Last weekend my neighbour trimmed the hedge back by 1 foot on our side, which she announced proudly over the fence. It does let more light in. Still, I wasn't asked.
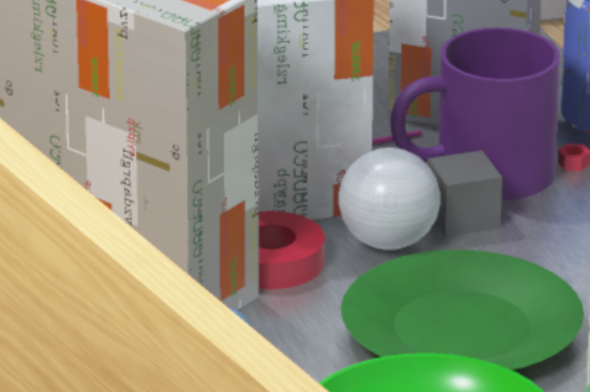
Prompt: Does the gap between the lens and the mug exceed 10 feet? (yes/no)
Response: No

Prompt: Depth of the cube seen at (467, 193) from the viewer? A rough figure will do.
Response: Approximately 8 feet

